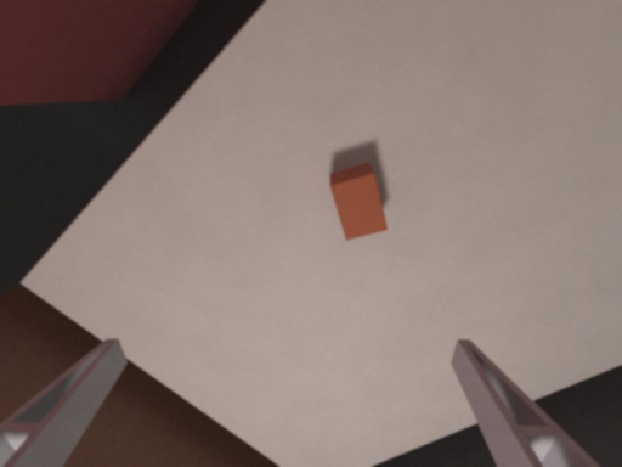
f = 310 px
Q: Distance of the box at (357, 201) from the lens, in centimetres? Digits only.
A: 31.2
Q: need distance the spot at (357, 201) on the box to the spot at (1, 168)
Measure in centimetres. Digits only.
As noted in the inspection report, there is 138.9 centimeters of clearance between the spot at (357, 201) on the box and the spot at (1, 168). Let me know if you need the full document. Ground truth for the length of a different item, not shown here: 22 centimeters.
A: 138.9
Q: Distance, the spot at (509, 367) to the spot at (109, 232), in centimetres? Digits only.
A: 60
